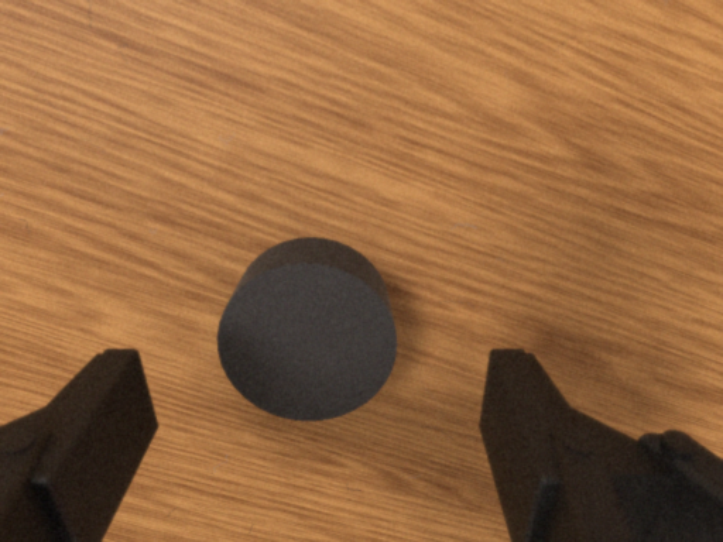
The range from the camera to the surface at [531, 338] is 15.7 cm.
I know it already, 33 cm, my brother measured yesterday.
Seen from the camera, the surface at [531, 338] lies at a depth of 33 cm.
